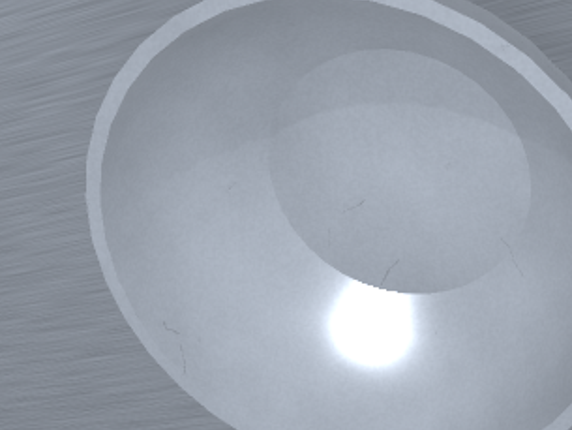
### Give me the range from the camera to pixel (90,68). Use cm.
About 25 cm.

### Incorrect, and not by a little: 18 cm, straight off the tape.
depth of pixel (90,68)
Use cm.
18 cm.

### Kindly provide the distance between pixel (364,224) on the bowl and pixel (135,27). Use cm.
About 5 cm.

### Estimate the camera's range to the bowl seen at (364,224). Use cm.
About 17 cm.

